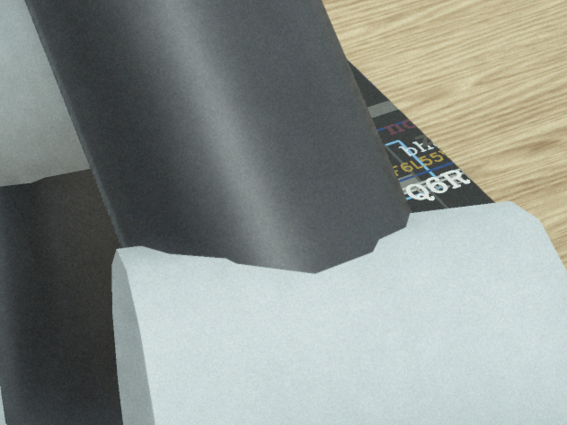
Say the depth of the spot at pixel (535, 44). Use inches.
96.6 in
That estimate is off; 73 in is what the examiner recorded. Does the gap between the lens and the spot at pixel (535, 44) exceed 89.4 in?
No
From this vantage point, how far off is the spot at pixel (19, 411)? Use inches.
17.4 in
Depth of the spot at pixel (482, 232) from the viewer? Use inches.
11.9 in
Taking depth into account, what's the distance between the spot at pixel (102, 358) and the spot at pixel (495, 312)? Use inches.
6.2 in
